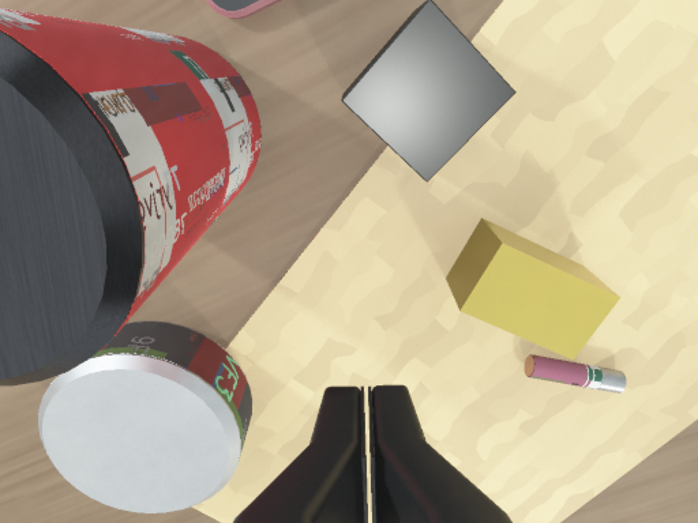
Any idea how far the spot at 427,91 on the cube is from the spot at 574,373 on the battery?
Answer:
~146 millimetres.
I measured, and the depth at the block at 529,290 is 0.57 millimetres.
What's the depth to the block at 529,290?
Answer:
I think there's been a mix-up: it looks like 178 millimetres, not 0.57 millimetres.
